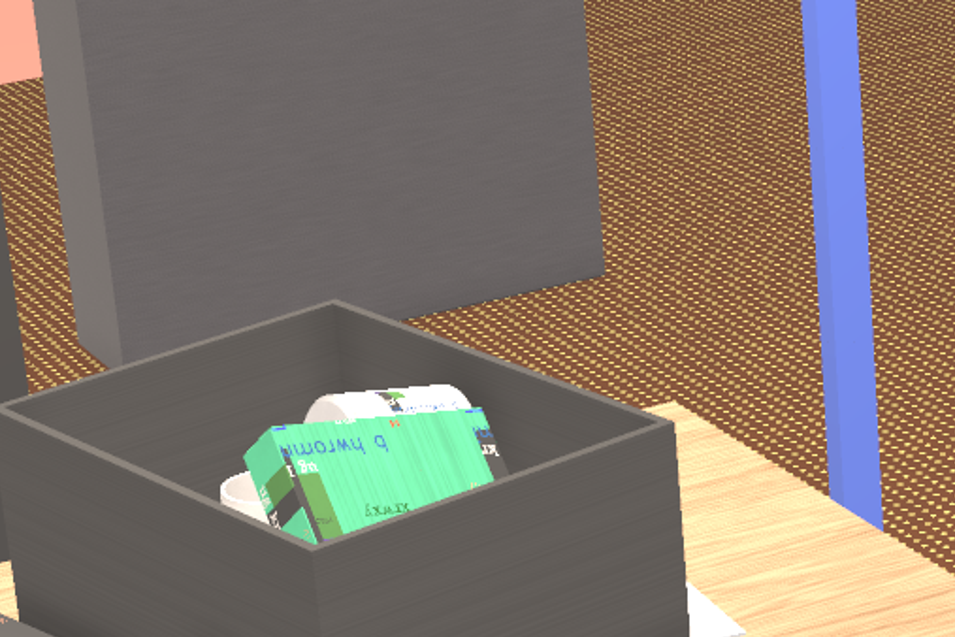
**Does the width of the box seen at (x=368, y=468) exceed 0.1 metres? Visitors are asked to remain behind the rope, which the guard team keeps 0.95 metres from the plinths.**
no

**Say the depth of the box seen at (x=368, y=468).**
2.66 metres

